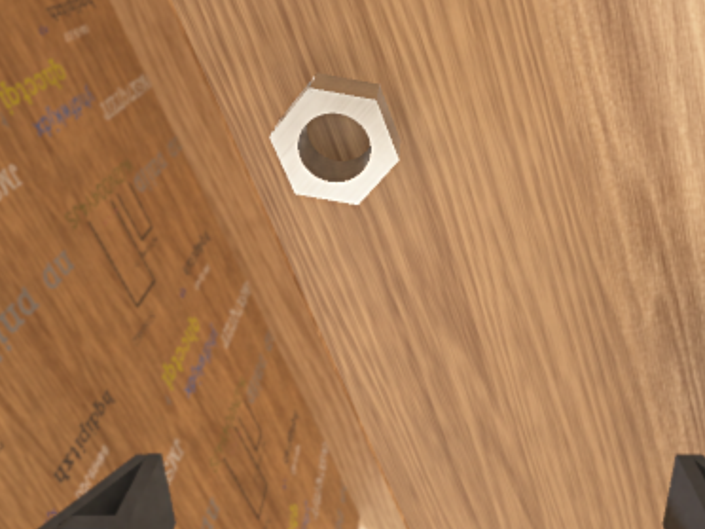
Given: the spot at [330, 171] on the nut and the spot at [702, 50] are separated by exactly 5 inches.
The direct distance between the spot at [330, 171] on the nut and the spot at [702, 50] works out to 5 inches.
